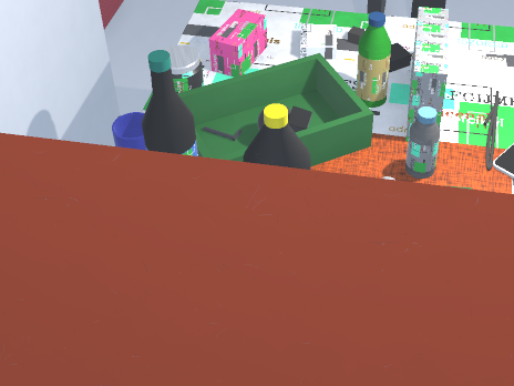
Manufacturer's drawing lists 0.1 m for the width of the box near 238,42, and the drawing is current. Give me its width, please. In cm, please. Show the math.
Physical span ≈ 10.0 cm (given)
There's nothing to calculate: the width is 10.0 cm.
